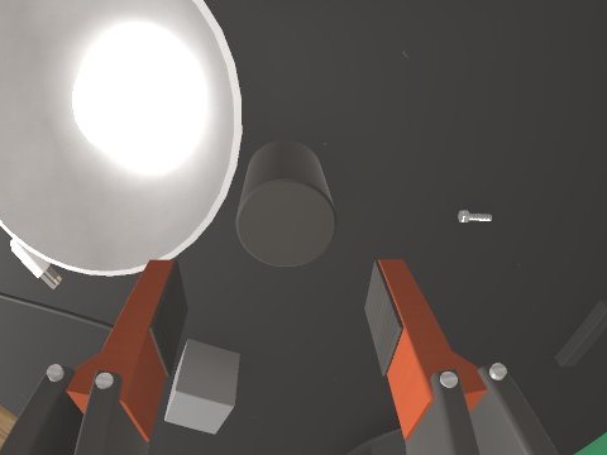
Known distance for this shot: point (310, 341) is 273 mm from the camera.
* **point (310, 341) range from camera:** 273 mm
